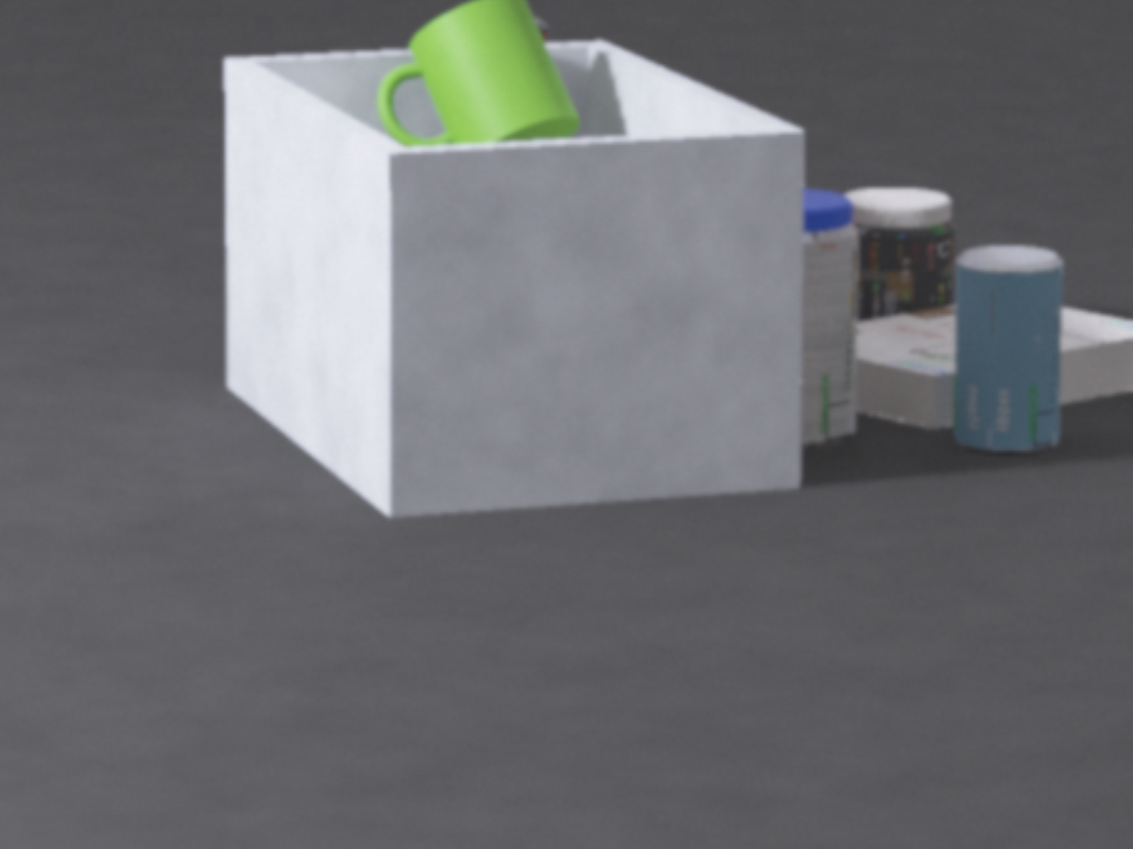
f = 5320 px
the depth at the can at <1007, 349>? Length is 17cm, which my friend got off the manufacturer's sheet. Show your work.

Actual size = 17.0 cm (from the question)
Edges: (1005, 454), (1010, 248)
Size in the image = sqrt((1010 - 1005)^2 + (454 - 248)^2) = 206 px
Distance = focal length * actual size / size in the image = 5320 * 17.0 / 206 = 439.0 cm
